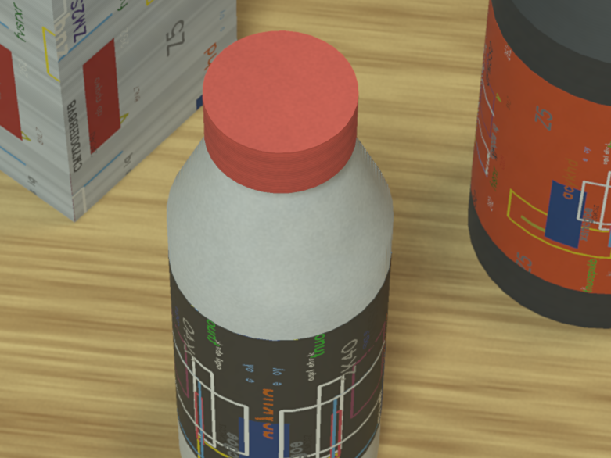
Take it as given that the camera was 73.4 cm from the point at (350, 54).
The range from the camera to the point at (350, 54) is 73.4 cm.
